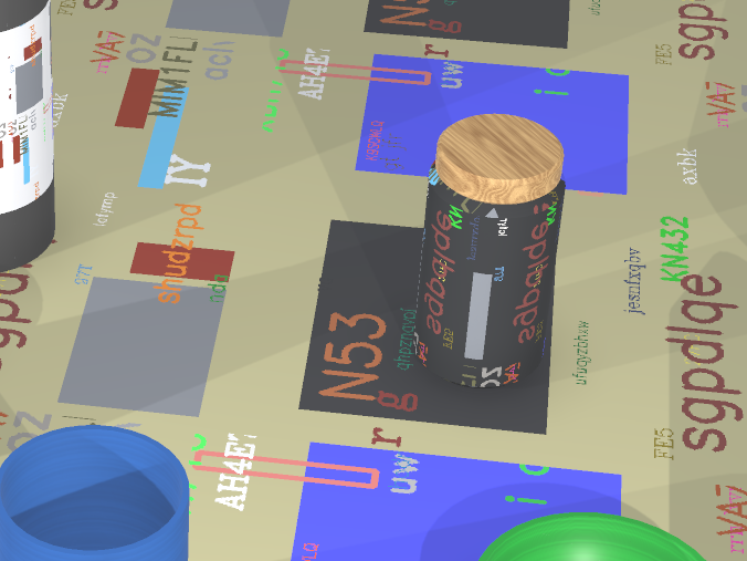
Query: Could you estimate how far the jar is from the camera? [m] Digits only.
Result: 1.28
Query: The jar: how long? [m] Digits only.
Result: 0.14
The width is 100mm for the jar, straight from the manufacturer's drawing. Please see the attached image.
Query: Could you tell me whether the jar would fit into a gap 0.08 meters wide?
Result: Nope
